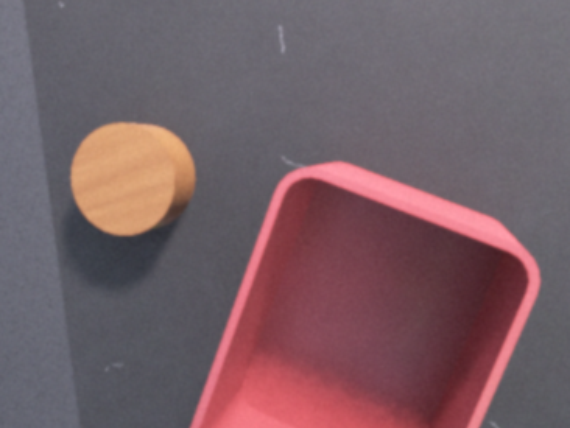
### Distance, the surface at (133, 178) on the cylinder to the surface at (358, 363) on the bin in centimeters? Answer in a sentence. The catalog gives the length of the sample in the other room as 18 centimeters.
The segment joining the surface at (133, 178) on the cylinder and the surface at (358, 363) on the bin has a length of 12.9 centimeters.

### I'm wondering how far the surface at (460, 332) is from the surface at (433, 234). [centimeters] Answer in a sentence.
The direct distance between the surface at (433, 234) and the surface at (460, 332) works out to 4.4 centimeters.

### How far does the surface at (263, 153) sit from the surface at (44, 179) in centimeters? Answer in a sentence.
The surface at (44, 179) and the surface at (263, 153) are 11.2 centimeters apart.

